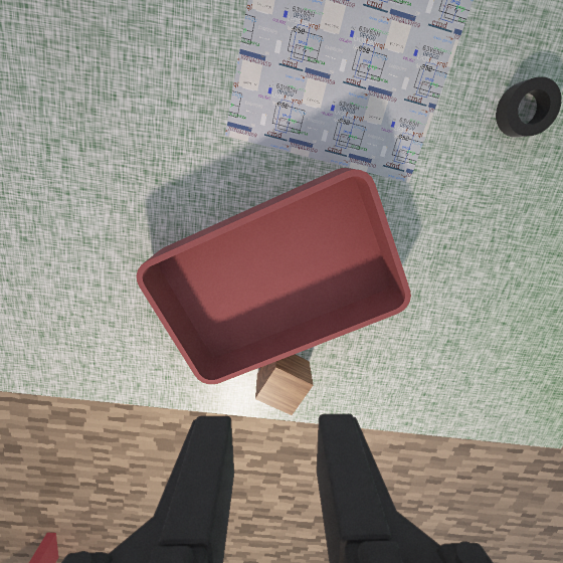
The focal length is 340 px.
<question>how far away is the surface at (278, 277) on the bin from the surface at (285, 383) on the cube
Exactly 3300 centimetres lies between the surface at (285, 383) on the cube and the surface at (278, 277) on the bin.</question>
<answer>I think there's been a mix-up: it looks like 12.7 centimetres, not 3300 centimetres.</answer>
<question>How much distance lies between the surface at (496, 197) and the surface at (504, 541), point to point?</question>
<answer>183.5 centimetres</answer>
